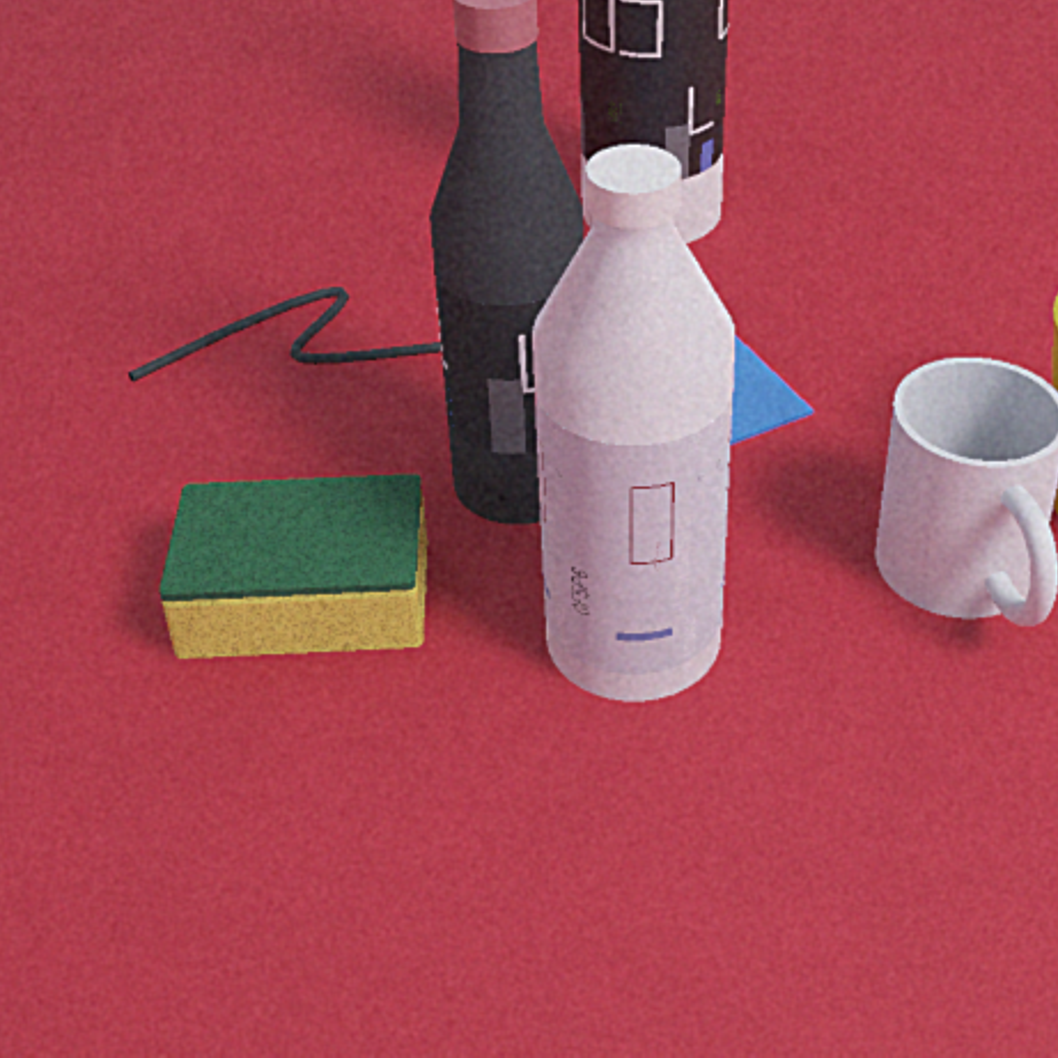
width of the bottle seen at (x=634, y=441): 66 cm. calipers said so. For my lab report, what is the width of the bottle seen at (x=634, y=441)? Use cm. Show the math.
66 cm can't be right, so I'll go by the picture.
Depth: about 55.7 cm
Edge pixels: (538, 422), (730, 422)
Size in the image = 730 - 538 = 192 px
Focal length: about 1630 px
Physical size = depth * size in the image / focal length = 55.7 * 192 / 1630 = 6.6 cm
